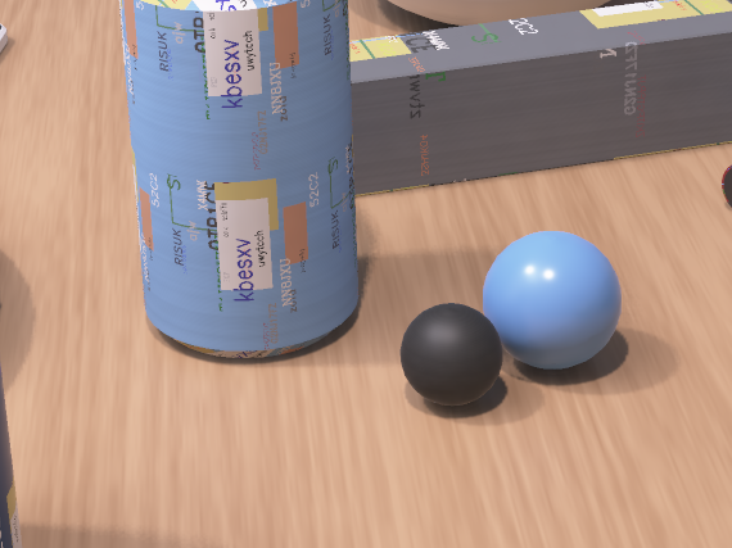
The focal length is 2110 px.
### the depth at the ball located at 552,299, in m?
0.634

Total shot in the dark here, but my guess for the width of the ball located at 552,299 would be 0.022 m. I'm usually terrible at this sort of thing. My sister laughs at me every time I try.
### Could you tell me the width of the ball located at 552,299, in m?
0.04

